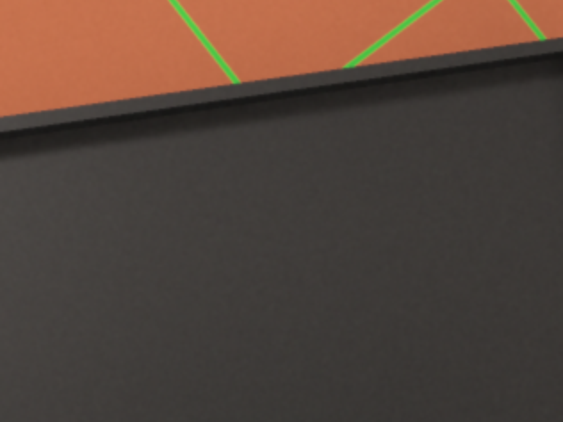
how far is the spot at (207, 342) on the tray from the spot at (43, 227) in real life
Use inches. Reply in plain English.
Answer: Straight-line distance, the spot at (207, 342) on the tray to the spot at (43, 227): 1.4 inches.
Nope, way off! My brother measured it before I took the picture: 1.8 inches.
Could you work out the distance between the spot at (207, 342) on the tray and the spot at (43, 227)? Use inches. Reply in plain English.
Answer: Between the spot at (207, 342) on the tray and the spot at (43, 227), the distance is 1.8 inches.
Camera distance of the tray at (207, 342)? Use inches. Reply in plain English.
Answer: The depth at the tray at (207, 342) is 10 inches.
